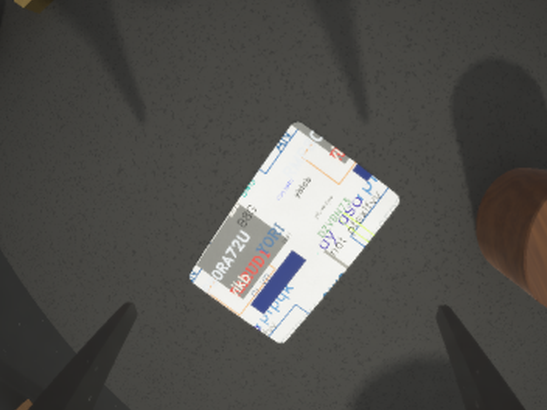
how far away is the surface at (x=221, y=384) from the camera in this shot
16.2 cm

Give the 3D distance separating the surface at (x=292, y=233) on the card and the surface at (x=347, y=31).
8.8 cm

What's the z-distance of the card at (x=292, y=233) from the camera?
14.2 cm

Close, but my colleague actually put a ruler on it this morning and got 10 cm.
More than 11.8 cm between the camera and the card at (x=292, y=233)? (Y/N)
N

